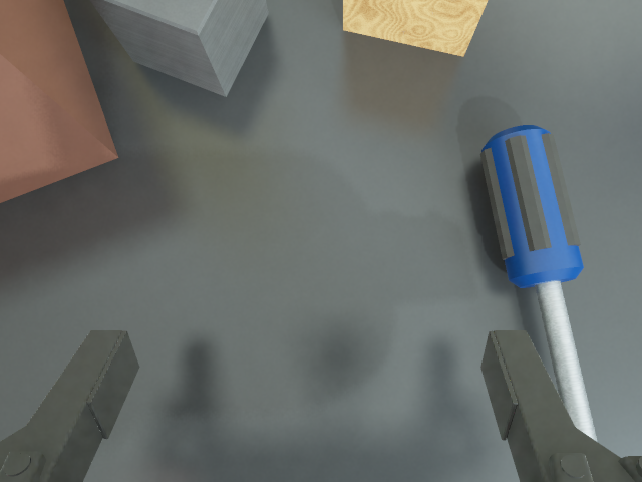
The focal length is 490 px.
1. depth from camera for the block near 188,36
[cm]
15.9 cm
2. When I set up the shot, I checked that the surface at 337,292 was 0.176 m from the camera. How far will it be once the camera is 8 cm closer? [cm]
9.6 cm
